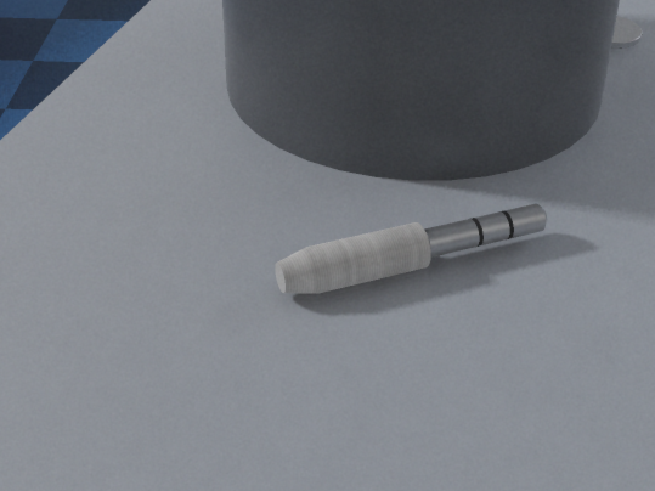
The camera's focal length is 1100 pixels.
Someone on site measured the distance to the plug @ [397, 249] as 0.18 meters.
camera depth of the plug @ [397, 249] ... 0.18 meters.
